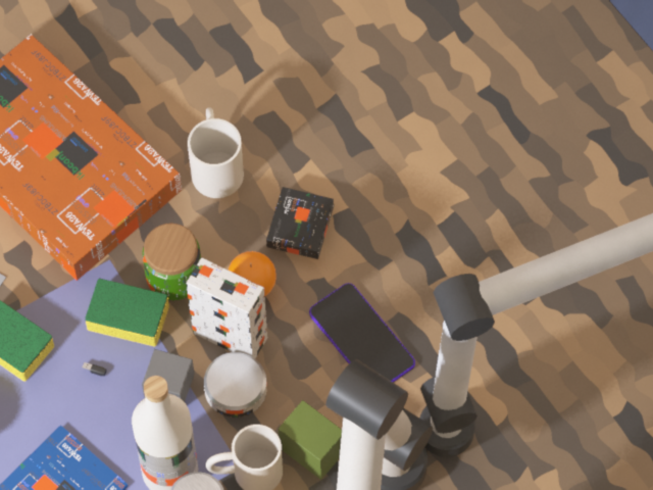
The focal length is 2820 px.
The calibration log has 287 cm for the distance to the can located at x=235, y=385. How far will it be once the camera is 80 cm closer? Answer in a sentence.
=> It works out to 207 cm.
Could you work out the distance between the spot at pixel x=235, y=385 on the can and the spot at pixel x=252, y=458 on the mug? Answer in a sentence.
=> It comes to 8 cm.
